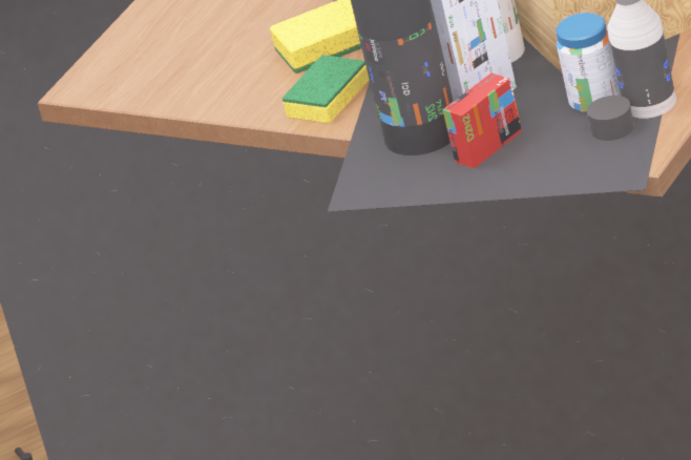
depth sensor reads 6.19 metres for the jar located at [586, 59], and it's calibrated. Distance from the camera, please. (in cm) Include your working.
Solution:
Distance = 619.0 cm (given)
Answer: 619.0 cm
